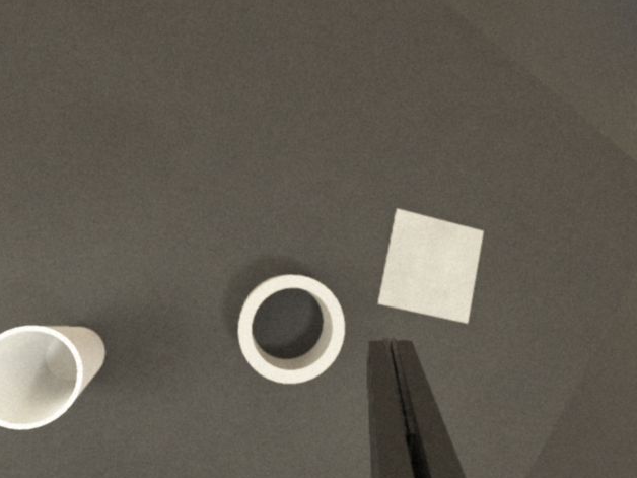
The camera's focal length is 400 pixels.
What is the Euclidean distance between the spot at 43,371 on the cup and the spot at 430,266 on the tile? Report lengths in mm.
396 millimetres
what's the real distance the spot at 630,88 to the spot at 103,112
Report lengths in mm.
1591 millimetres
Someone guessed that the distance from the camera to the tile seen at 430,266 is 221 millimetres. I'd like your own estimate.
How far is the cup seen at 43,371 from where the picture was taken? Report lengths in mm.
366 millimetres
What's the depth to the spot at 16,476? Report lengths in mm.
367 millimetres
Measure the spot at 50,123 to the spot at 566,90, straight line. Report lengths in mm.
1423 millimetres
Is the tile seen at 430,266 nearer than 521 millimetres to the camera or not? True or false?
True
